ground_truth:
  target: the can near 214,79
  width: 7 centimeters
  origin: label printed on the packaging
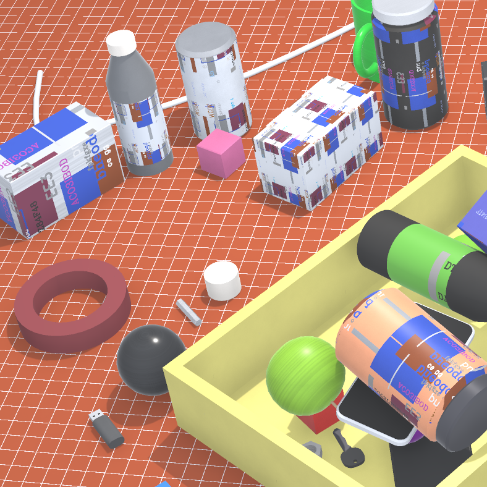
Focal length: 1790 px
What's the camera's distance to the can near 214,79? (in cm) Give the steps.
Real size = 7.0 cm (as stated)
Edge pixels: (184, 86), (242, 75)
Apparent size = √((242 − 184)² + (86 − 75)²) = 59 px
Depth = focal length × real size ÷ apparent size = 1790 × 7.0 ÷ 59 = 212.4 cm
